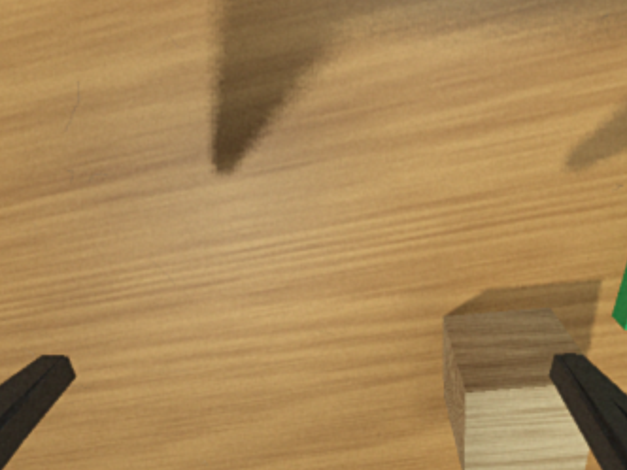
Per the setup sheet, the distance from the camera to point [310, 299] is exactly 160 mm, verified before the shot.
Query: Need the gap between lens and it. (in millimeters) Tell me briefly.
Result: Point [310, 299] sits 160 mm from the camera.
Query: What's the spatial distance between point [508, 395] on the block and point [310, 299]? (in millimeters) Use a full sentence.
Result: As the crow flies, point [508, 395] on the block to point [310, 299] is 74 mm.
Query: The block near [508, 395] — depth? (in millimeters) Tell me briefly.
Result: The block near [508, 395] is at a depth of 121 mm.
